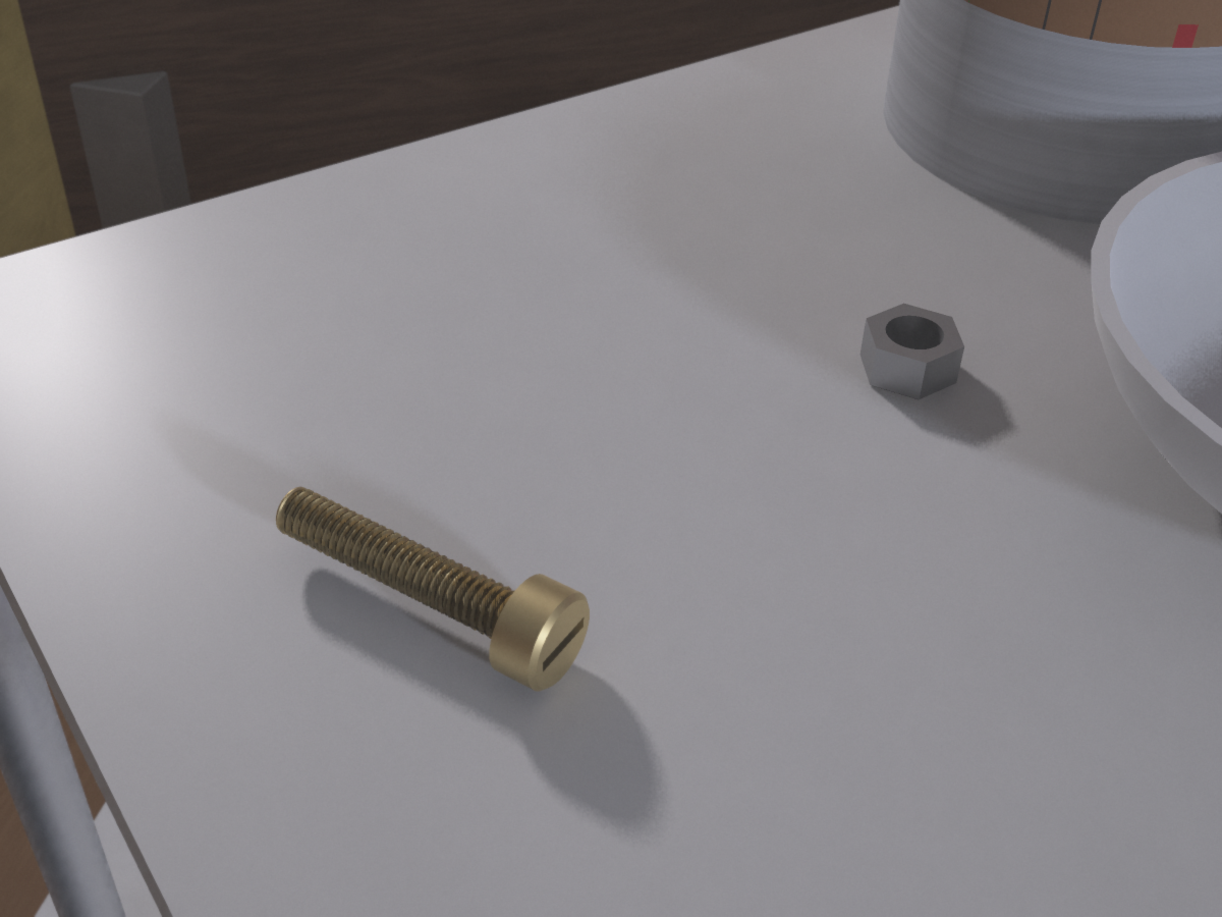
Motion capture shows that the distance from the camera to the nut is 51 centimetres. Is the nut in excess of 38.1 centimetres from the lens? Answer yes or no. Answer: yes
